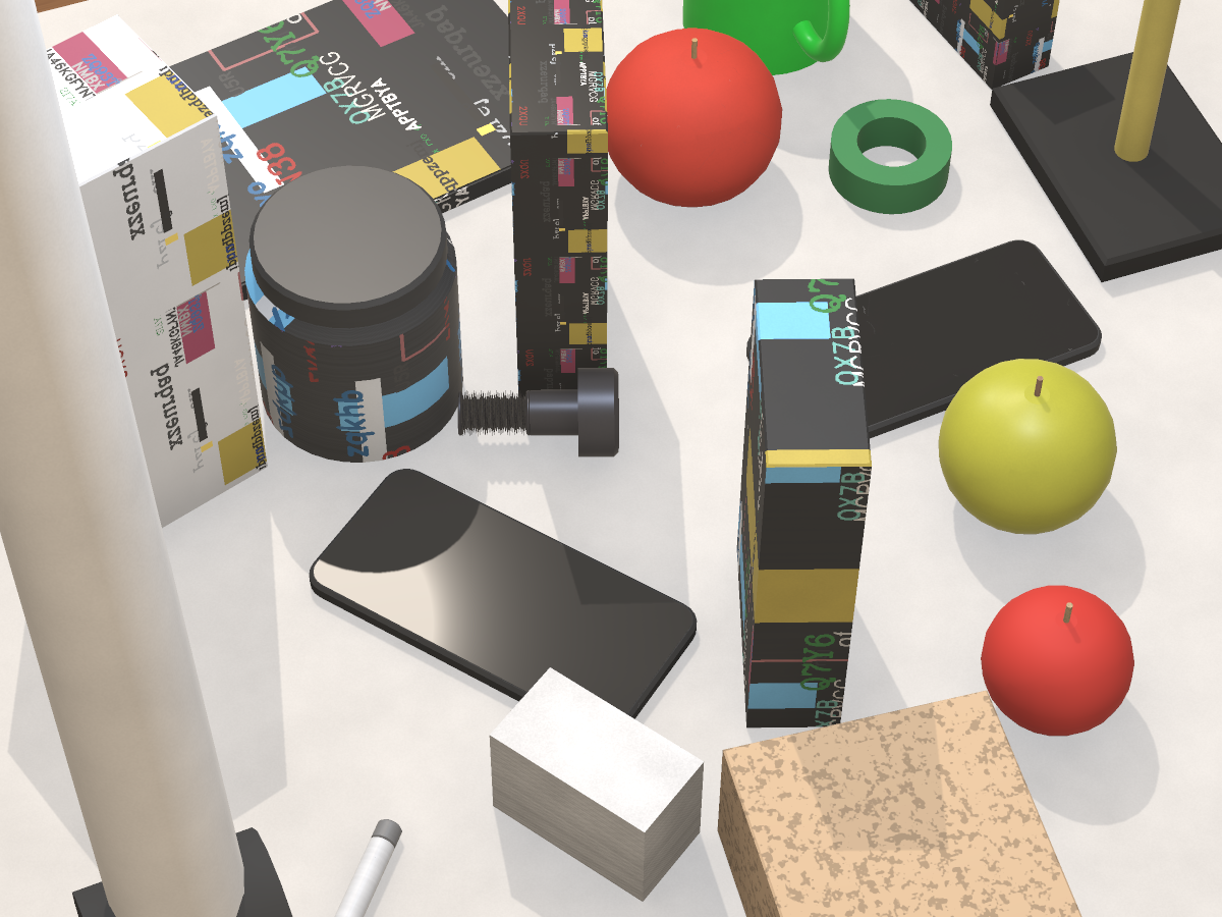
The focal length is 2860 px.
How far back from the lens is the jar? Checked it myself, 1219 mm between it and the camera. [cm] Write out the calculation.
Distance from the camera ≈ 121.9 cm (your figure)
So the depth is 121.9 cm.
